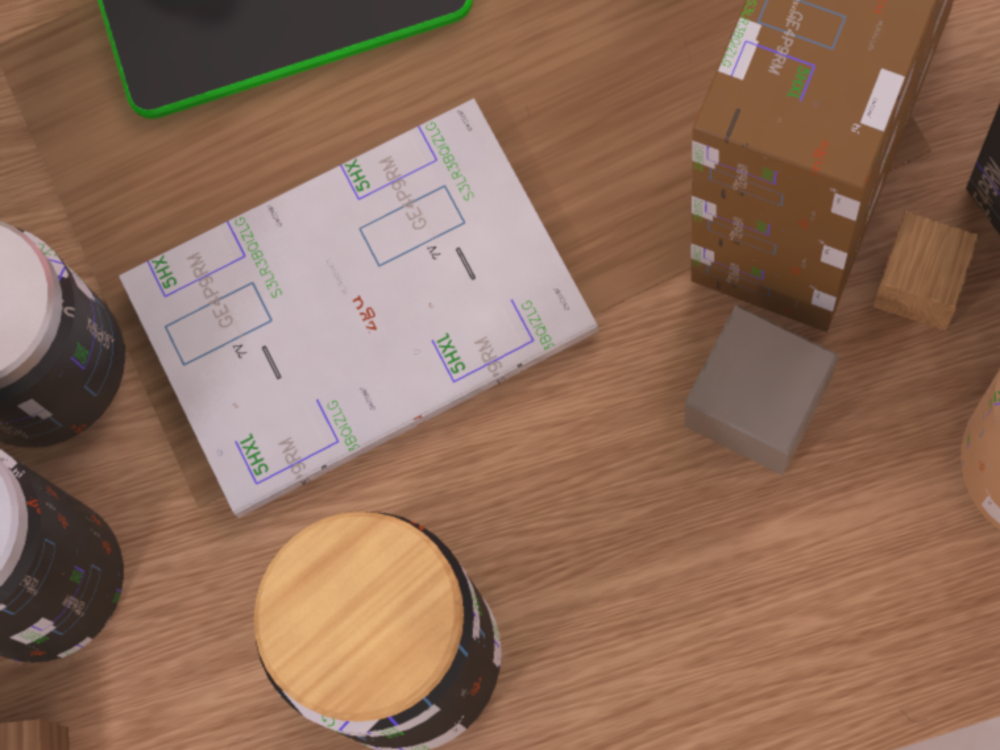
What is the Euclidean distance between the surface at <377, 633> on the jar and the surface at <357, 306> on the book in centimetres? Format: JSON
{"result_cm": 20.9}
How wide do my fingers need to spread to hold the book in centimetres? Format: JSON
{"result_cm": 11.9}
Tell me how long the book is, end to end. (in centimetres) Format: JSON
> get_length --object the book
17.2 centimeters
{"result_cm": 17.2}
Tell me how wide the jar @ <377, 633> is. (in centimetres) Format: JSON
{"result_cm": 7.8}
